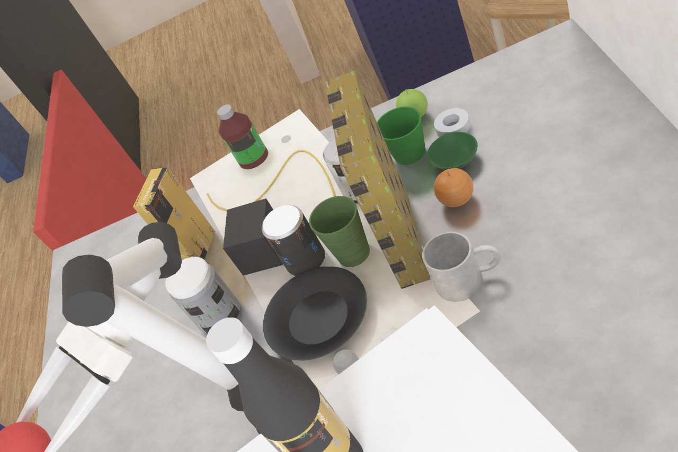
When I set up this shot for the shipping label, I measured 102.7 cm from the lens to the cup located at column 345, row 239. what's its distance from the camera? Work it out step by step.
Distance from the camera = 102.7 cm (given)
No estimate is needed, so the answer is 102.7 cm.
